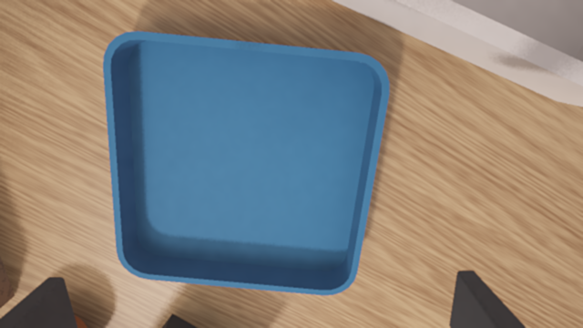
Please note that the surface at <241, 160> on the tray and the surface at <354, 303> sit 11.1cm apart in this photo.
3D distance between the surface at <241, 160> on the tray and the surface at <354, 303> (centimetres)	11.1
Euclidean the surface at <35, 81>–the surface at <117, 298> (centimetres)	13.1
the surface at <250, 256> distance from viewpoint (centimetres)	20.1
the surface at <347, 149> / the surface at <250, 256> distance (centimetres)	8.1
